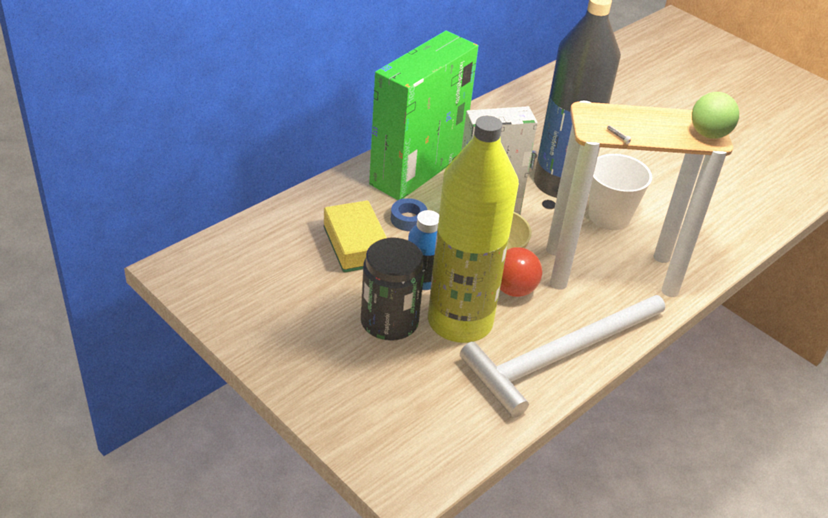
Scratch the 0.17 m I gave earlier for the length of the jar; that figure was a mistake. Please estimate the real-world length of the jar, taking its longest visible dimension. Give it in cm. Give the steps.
Distance ≈ 125.7 cm
Edge pixels: (390, 340), (395, 238)
Apparent size = sqrt((395 - 390)^2 + (340 - 238)^2) = 102 px
Focal length ≈ 1000 px
Actual size = distance * apparent size / focal length = 125.7 * 102 / 1000 = 12.8 cm
